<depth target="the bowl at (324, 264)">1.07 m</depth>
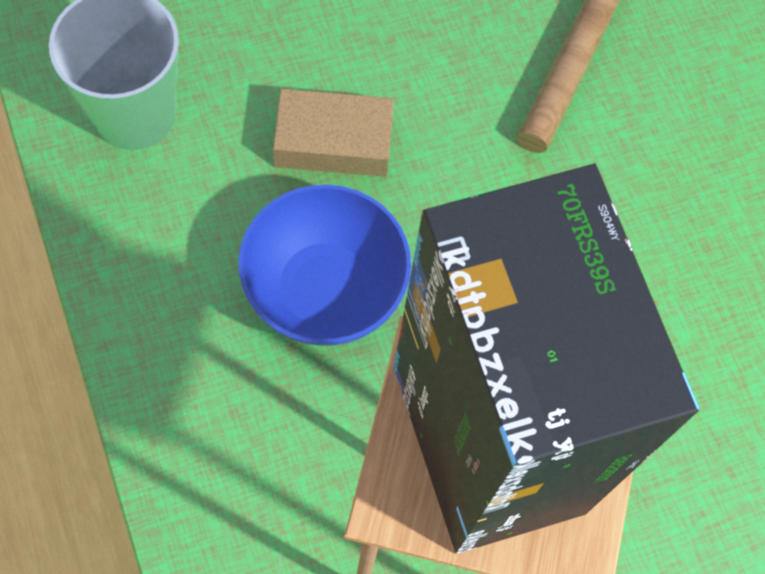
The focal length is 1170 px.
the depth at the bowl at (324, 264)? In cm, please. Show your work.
Distance = 107.0 cm (given)
So the depth is 107.0 cm.
